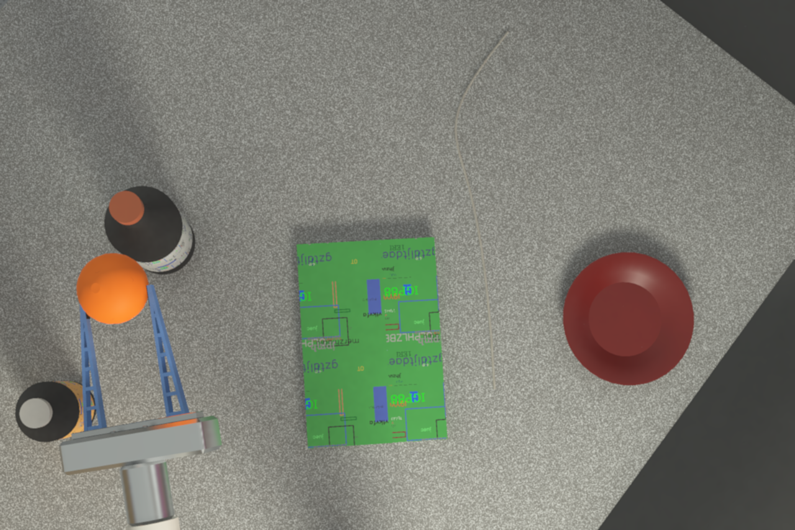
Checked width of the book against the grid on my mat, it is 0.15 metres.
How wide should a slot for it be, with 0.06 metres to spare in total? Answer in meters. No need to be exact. 0.21 metres
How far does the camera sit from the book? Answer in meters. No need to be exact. about 1.31 metres
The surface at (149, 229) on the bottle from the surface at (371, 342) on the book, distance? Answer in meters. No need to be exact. about 0.31 metres
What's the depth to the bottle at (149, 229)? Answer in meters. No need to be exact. about 1.11 metres
